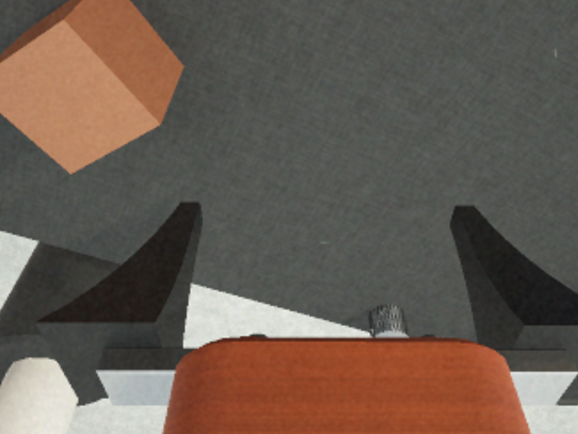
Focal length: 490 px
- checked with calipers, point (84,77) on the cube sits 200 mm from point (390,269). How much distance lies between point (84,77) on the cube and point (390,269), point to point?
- 200 mm.
